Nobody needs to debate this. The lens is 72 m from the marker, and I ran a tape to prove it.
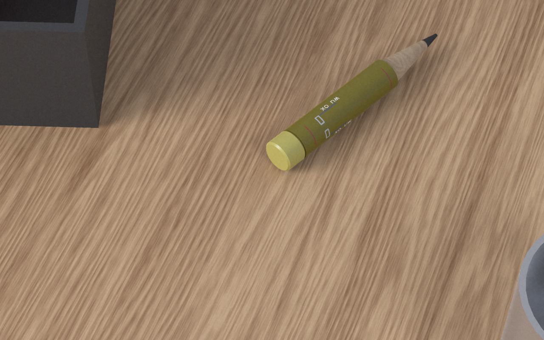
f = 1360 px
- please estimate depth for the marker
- 72 m can't be right. It looks like about 72.5 centimeters.
